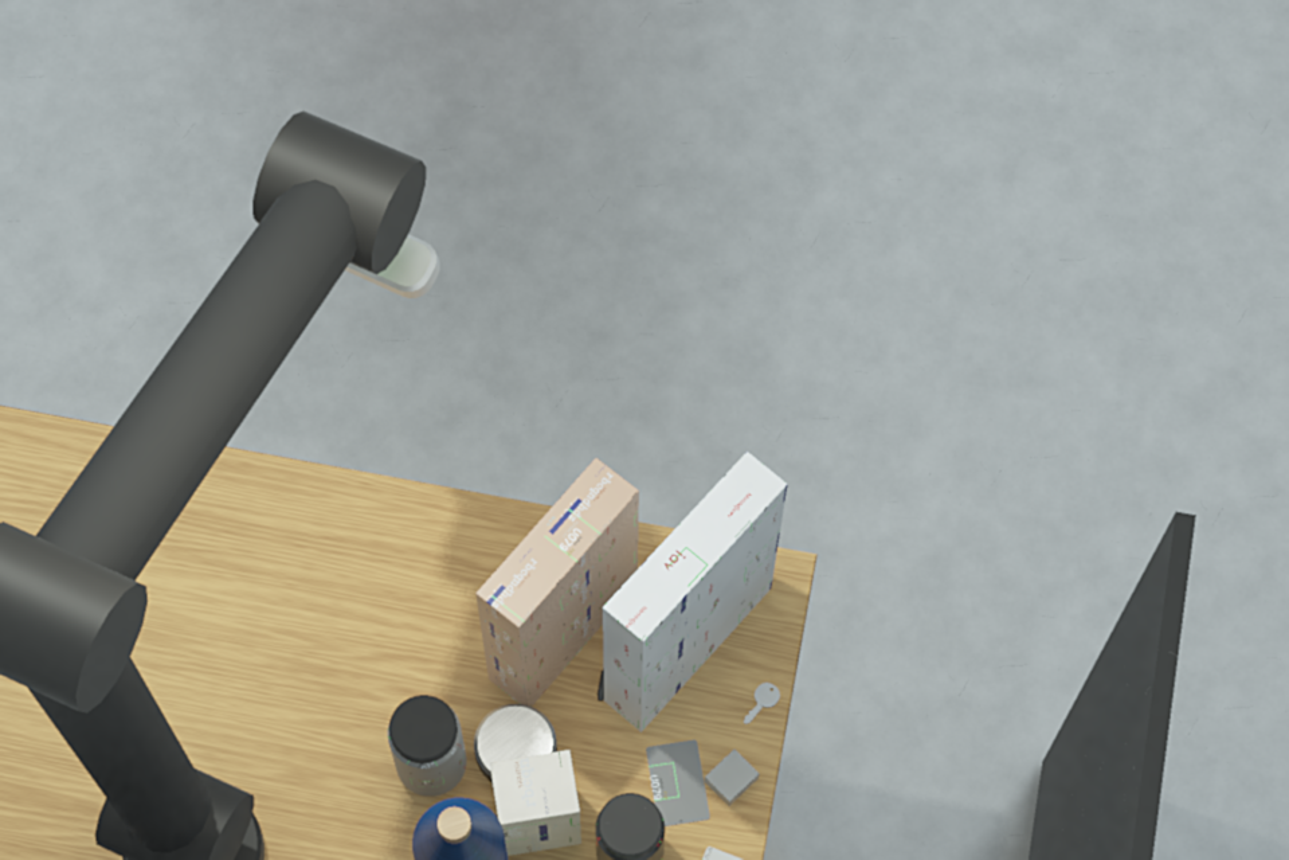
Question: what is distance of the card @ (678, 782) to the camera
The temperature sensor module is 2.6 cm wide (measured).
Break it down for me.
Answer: Actual size ≈ 5.2 cm
Endpoints: (653, 787), (702, 779)
Size in the image = √((702 − 653)² + (787 − 779)²) = 50 px
Focal length ≈ 2830 px
Depth = focal length × actual size / size in the image = 2830 × 5.2 / 50 = 294.3 cm
